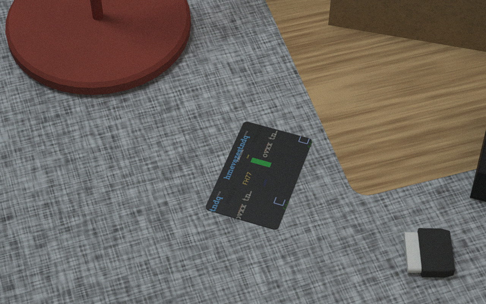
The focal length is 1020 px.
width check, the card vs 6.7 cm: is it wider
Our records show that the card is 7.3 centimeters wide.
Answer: yep
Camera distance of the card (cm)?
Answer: 98.8
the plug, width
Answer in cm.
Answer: 4.3
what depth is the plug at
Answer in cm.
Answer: 92.1
